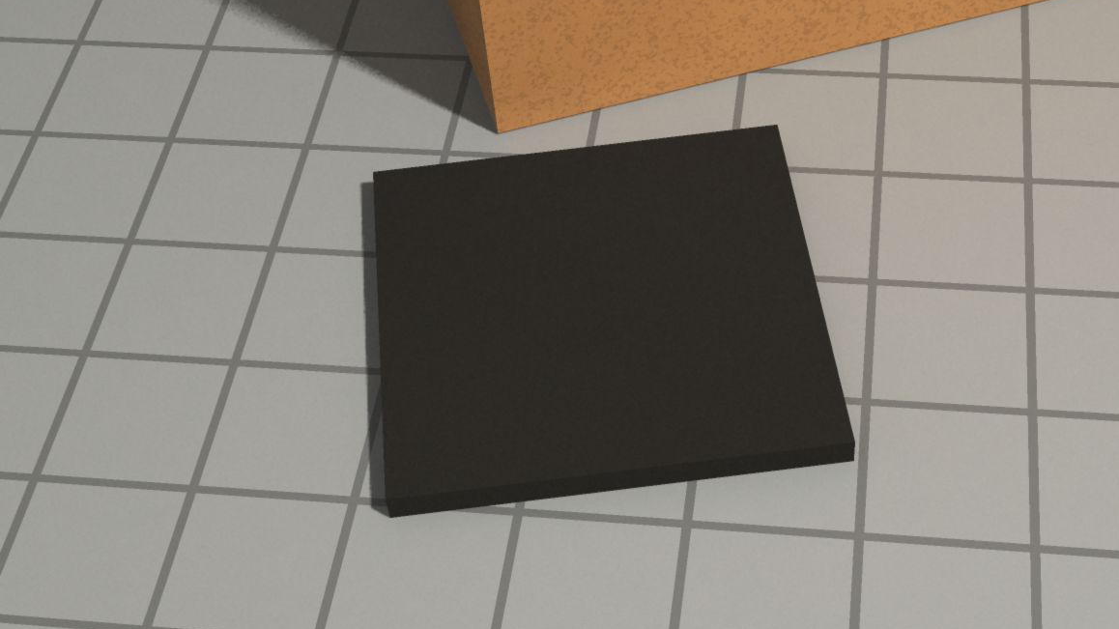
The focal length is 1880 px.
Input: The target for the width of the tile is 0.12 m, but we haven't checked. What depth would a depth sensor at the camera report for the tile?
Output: 0.452 m
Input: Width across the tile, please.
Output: 0.106 m
